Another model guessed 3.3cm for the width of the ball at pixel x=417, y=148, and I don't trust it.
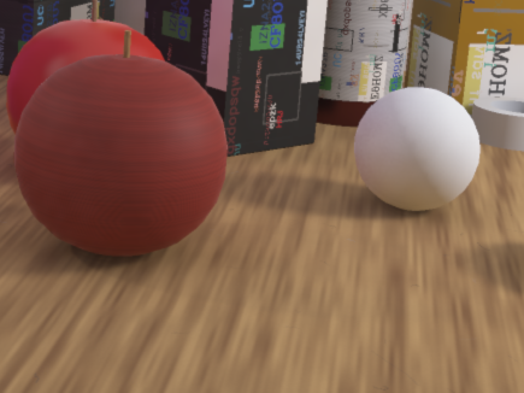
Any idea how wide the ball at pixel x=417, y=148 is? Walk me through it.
Depth ≈ 56.3 cm
Endpoints: (374, 192), (461, 105)
Apparent size = √((461 - 374)² + (192 - 105)²) = 123 px
Focal length ≈ 1290 px
Physical size = depth · apparent size / focal length = 56.3 · 123 / 1290 = 5.4 cm
